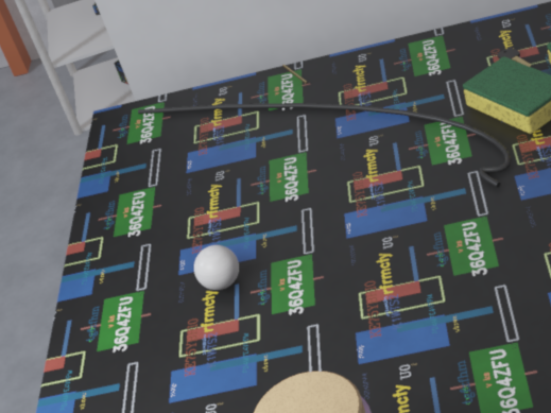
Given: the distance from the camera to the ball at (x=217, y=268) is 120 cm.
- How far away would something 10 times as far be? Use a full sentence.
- That comes to 1200 cm.
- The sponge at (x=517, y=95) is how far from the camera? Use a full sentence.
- The sponge at (x=517, y=95) is at a depth of 130 cm.
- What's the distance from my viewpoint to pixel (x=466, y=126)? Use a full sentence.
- The z-distance from the camera to pixel (x=466, y=126) is 132 cm.
